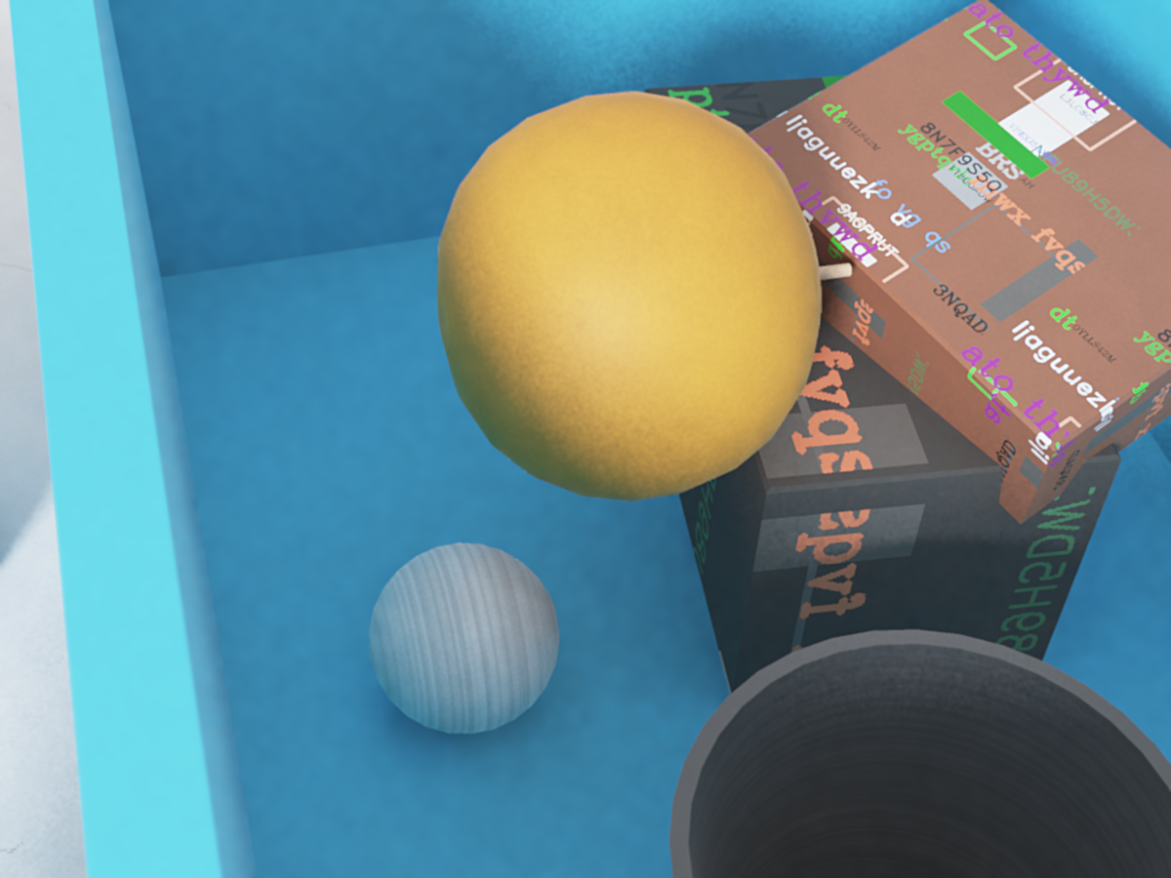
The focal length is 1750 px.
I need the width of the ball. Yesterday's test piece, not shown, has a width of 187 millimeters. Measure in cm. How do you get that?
Distance ≈ 35.9 cm
Edge pixels: (369, 638), (558, 638)
Apparent span = 558 − 369 = 189 px
Physical span = distance × apparent span / focal length = 35.9 × 189 / 1750 = 3.9 cm
